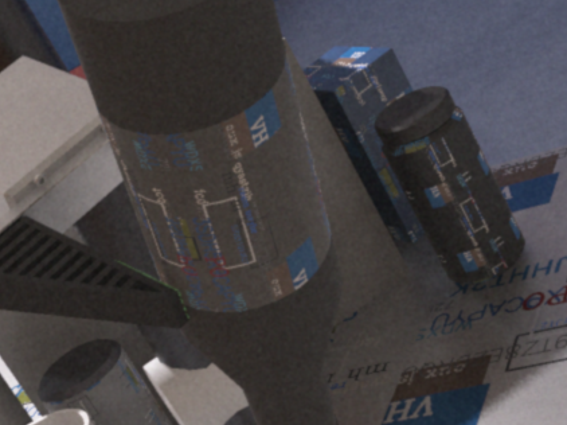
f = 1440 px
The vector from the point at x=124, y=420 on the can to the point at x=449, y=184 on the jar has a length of 11.2 inches.
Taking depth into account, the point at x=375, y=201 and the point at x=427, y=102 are 6.9 inches apart.
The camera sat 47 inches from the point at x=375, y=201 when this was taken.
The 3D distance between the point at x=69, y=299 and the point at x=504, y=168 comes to 31.1 inches.
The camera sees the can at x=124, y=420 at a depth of 38.7 inches.
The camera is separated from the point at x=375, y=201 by 47 inches.
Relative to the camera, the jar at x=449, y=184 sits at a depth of 40.8 inches.
